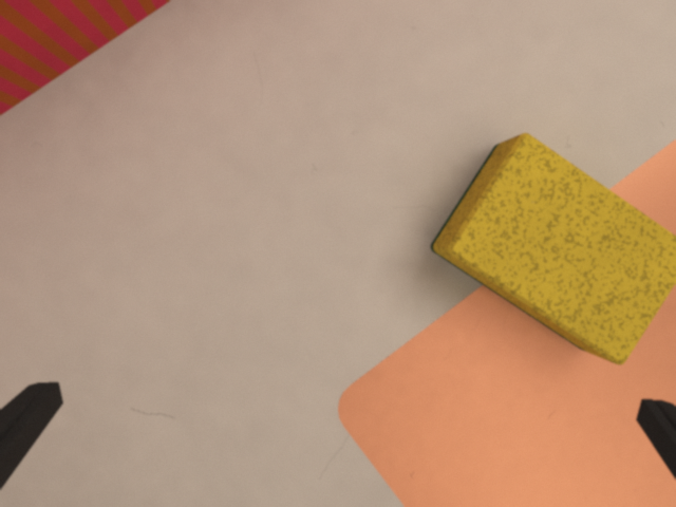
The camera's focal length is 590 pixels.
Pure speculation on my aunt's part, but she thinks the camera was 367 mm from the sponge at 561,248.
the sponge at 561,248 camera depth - 292 mm
